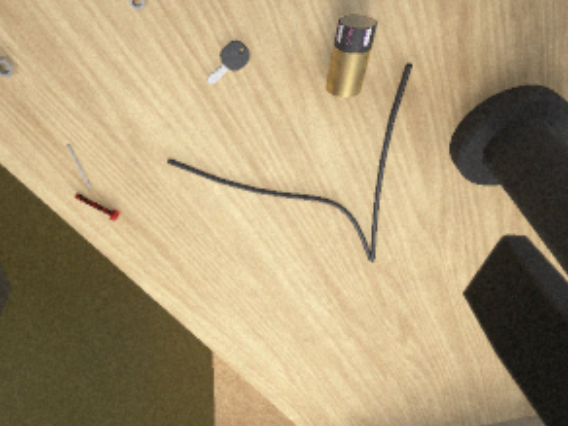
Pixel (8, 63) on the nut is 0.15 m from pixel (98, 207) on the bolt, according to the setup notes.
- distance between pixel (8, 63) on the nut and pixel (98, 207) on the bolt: 0.15 m.
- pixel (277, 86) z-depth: 0.35 m.
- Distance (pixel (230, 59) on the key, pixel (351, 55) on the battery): 0.09 m.
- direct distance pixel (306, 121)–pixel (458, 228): 0.23 m.
